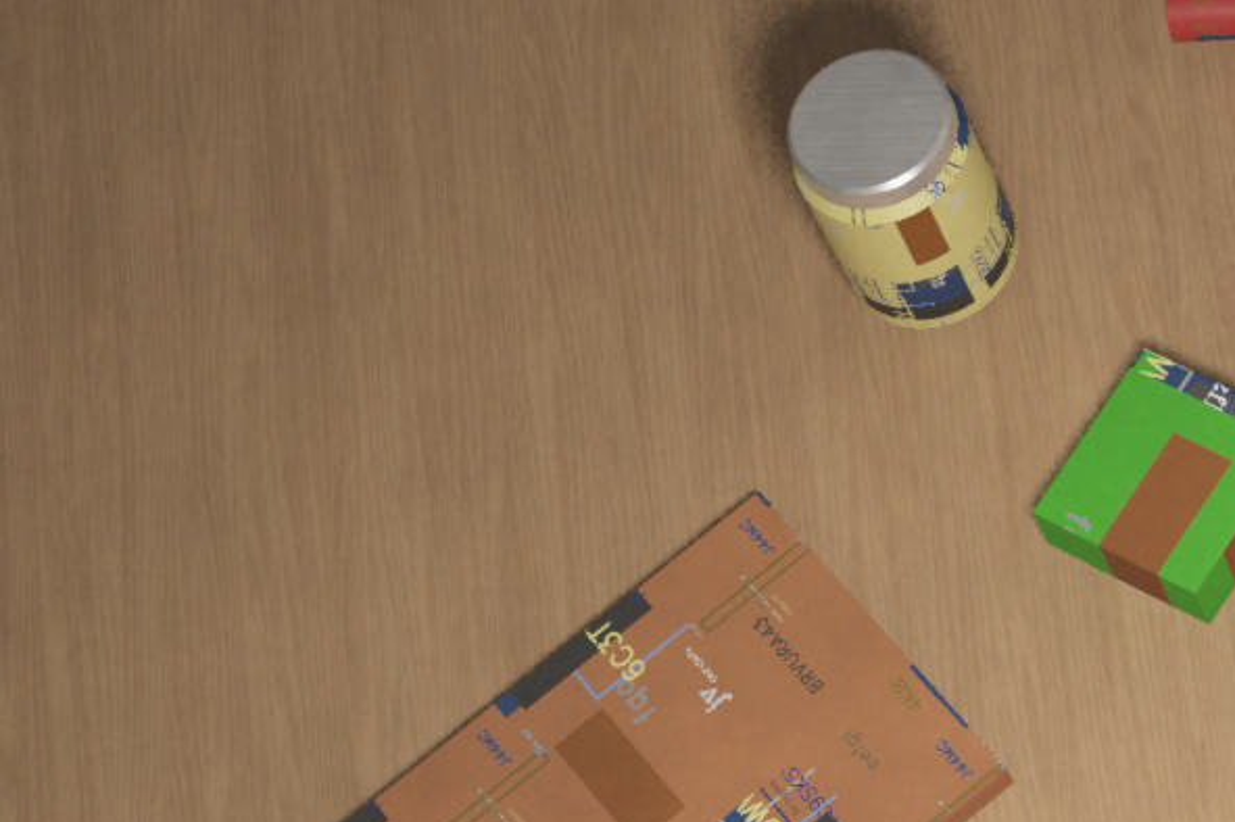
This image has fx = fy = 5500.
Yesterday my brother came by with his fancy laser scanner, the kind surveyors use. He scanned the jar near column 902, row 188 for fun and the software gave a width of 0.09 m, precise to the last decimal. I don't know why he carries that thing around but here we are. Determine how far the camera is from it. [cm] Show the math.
True size ≈ 9.0 cm, as given
Opposite edges: (820, 229), (980, 149)
Size in the image = √((980 - 820)² + (229 - 149)²) = 179 px
Distance from the camera = focal length × true size / size in the image = 5500 × 9.0 / 179 = 276.5 cm
